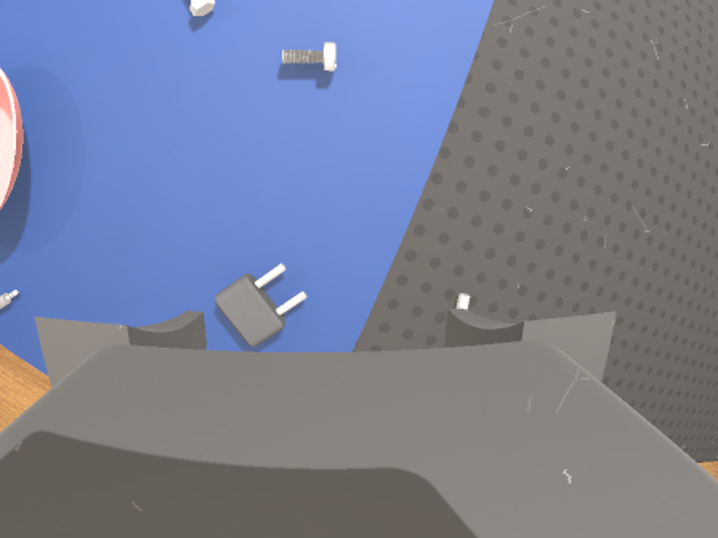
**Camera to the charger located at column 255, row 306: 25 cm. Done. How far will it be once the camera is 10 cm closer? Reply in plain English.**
Going by the figure you gave, it's 15 cm.

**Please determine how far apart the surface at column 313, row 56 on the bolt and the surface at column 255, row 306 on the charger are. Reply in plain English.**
Straight line: 16.1 cm.

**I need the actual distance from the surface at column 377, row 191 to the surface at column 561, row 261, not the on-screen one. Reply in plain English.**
It comes to 14.8 cm.

